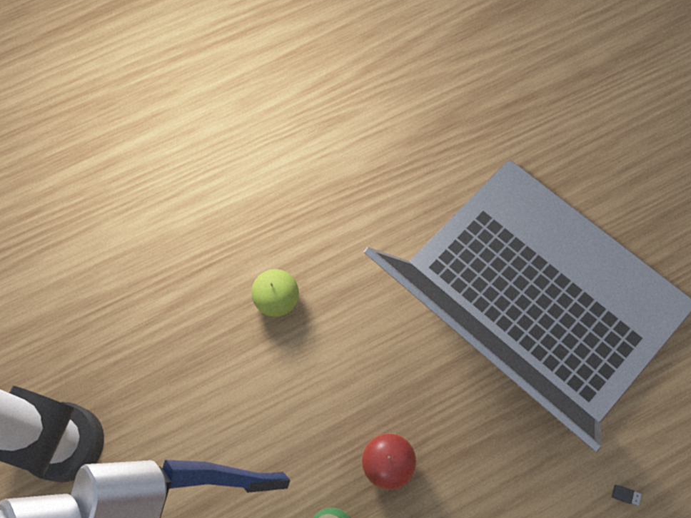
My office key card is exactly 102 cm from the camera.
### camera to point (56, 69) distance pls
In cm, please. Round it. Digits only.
118

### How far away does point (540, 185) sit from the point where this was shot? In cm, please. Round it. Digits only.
105

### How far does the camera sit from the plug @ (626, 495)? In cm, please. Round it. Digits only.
90

